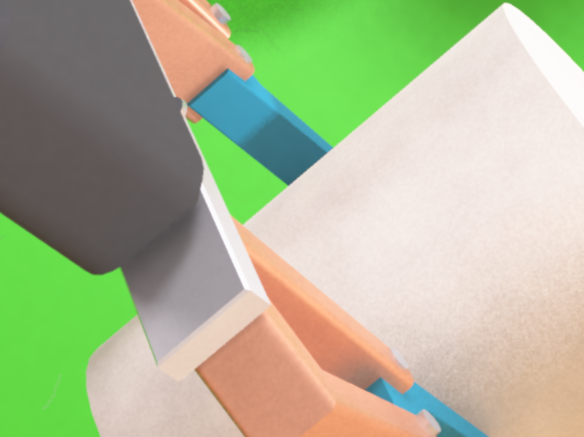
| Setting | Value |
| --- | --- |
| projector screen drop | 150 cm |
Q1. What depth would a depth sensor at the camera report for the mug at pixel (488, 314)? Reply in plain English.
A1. 37.5 cm from the camera.

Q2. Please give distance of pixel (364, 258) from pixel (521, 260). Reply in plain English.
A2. It comes to 2.9 cm.

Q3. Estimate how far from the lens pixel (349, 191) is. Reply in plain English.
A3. It's about 39.2 cm away.

